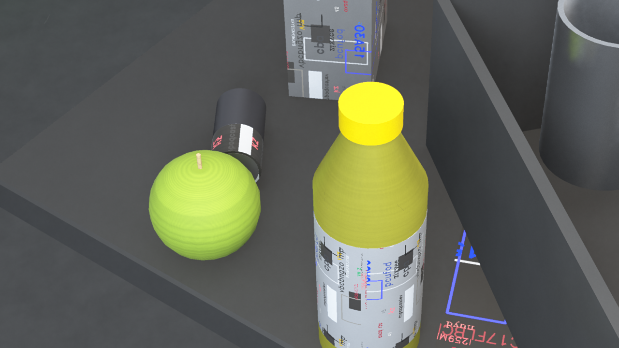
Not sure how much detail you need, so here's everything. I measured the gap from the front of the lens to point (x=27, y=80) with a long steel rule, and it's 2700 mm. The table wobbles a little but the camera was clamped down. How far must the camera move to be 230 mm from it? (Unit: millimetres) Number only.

2470

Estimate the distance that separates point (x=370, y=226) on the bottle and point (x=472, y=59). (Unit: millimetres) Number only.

171

